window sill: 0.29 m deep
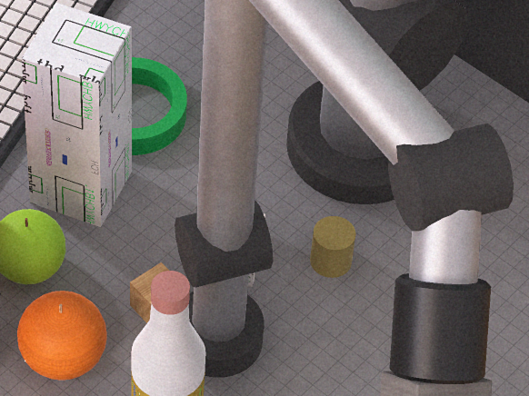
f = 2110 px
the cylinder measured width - 0.04 m
